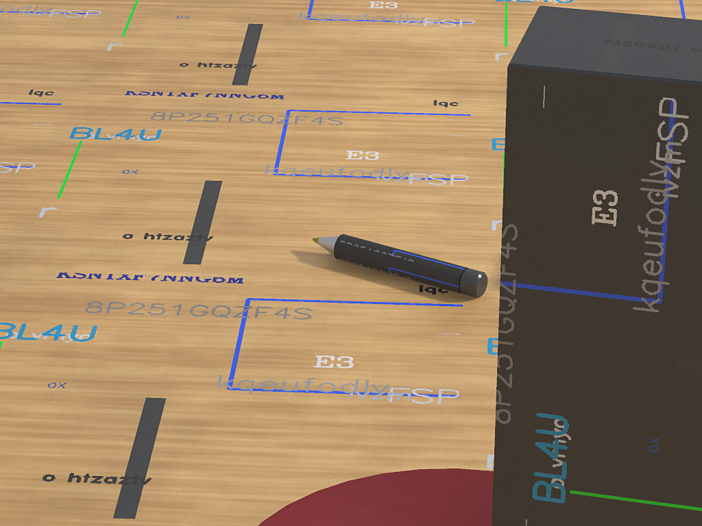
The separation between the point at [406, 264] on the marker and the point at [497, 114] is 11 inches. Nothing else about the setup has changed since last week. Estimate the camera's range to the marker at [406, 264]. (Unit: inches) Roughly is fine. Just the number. 60
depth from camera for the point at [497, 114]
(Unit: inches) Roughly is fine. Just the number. 69
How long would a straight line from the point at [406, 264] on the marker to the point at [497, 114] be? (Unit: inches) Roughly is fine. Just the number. 11
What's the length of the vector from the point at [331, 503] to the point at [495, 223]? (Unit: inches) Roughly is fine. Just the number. 16
